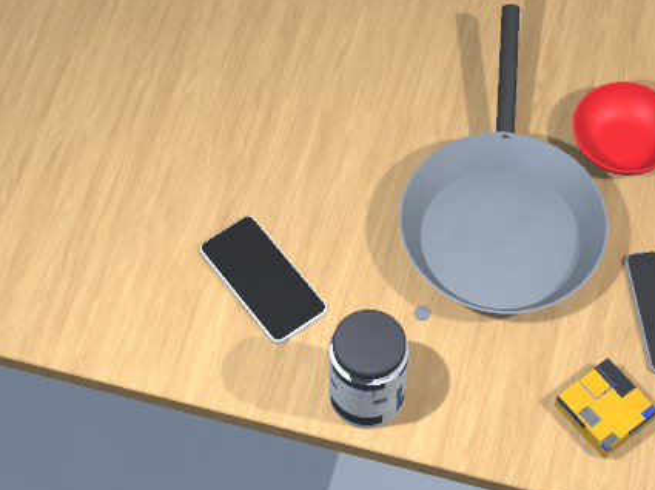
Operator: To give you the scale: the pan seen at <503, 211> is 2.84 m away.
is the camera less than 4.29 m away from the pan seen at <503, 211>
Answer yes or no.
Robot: Yes.
